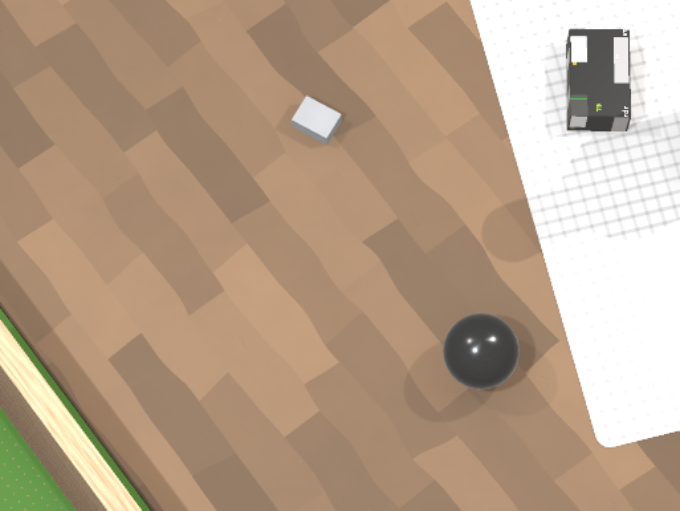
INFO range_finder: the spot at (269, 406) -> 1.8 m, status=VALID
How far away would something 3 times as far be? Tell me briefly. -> That comes to 5.4 m.
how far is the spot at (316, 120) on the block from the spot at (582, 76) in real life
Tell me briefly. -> It comes to 0.2 m.
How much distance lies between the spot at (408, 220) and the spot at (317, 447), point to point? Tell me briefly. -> It comes to 0.2 m.
